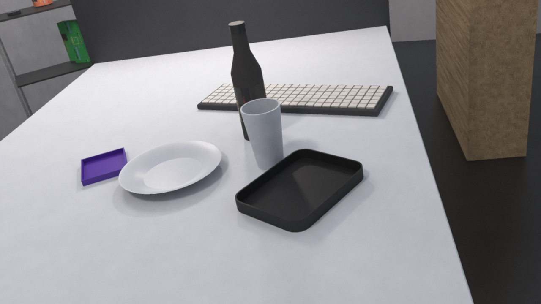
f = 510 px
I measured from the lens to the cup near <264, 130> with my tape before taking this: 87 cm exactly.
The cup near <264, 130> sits 87 cm from the camera.
